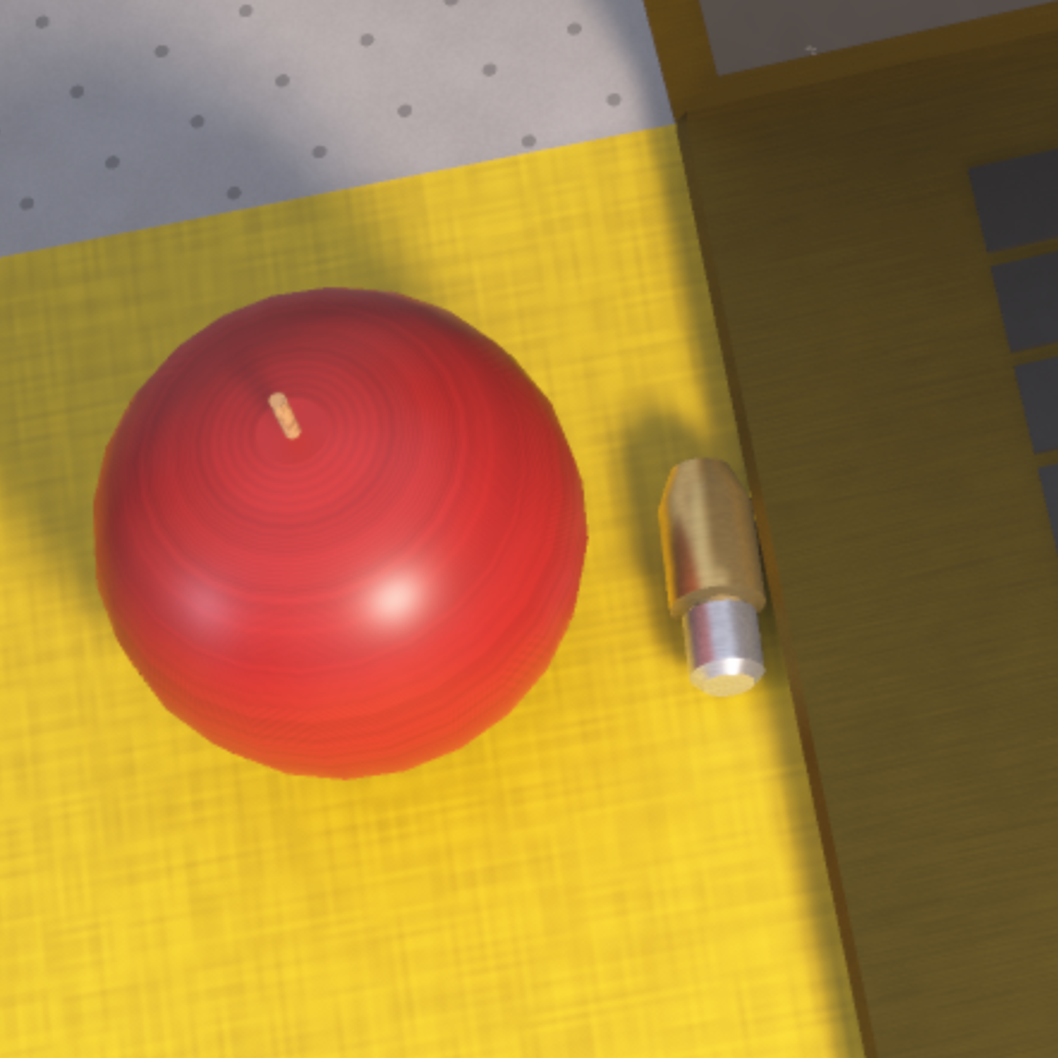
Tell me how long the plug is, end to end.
It measures roughly 0.04 m.
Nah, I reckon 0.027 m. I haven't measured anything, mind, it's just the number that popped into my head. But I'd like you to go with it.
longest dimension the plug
Around 0.04 m, longest side.
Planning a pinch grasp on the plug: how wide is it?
Probably around 0.015 m.
